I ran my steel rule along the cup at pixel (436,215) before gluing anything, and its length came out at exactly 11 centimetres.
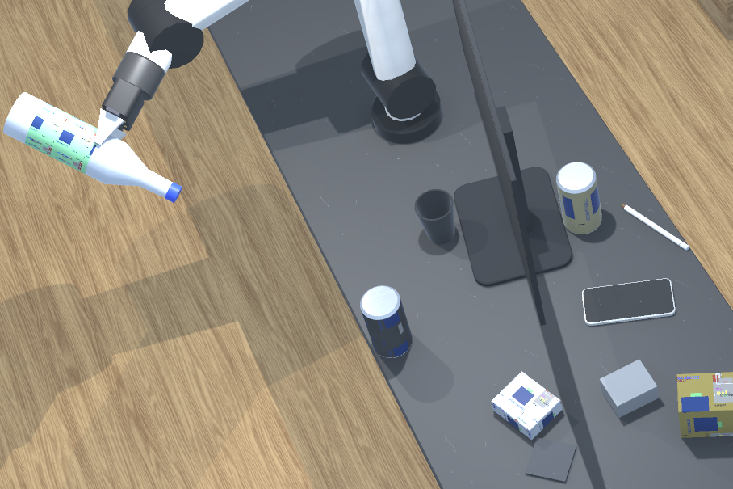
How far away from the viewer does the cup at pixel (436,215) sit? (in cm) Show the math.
Physical span ≈ 11.0 cm, as given
Opposite edges: (426, 190), (451, 239)
Span in pixels = √((451 - 426)² + (239 - 190)²) = 55 px
Focal length ≈ 1840 px
Depth = focal length × physical span / span in pixels = 1840 × 11.0 / 55 = 368.0 cm
